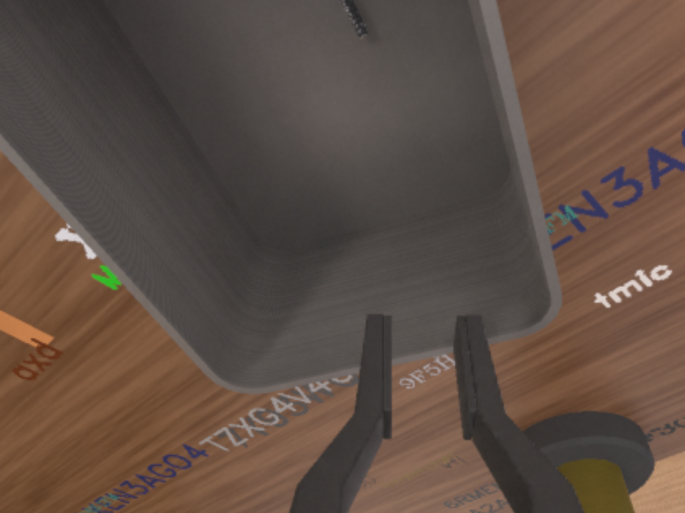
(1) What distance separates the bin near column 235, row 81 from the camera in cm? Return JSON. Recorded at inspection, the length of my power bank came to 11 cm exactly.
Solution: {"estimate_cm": 20.8}
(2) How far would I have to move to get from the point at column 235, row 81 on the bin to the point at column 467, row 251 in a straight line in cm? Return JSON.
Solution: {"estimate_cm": 10.9}
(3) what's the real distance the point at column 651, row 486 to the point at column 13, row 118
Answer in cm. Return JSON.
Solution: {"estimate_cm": 249.6}
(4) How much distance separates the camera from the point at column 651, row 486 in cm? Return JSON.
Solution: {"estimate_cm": 208.2}
